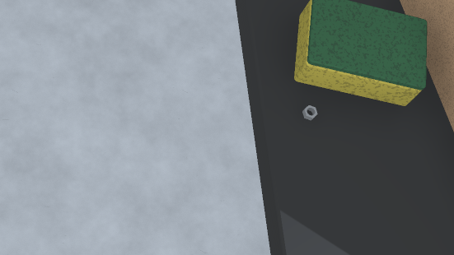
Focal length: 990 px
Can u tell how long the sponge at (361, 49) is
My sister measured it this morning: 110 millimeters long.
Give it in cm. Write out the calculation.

Physical span ≈ 11.0 cm (from the question)
So the length is 11.0 cm.
